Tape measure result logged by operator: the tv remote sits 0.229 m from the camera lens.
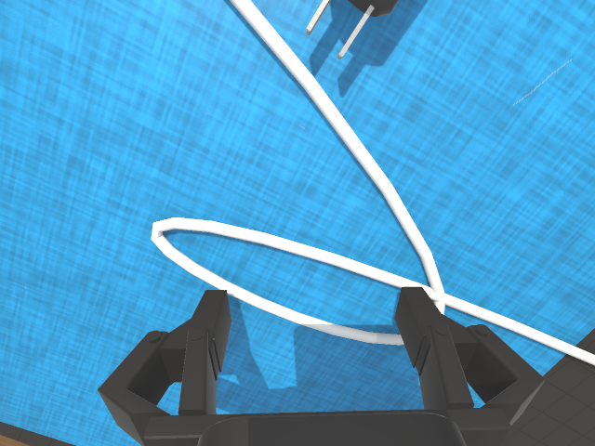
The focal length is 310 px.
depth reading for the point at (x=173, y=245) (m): 0.14
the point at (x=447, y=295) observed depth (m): 0.144
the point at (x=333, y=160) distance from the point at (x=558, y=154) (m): 0.09
